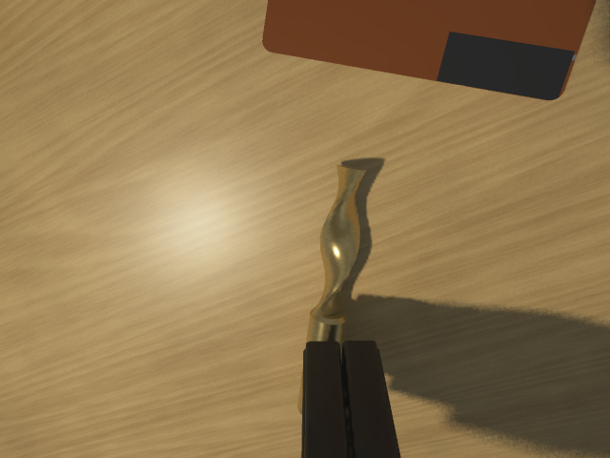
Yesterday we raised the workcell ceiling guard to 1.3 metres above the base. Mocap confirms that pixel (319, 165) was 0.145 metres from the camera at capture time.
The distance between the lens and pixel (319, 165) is 0.145 metres.
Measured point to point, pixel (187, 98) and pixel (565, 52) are 0.135 metres apart.
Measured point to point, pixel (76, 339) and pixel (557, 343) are 0.216 metres apart.
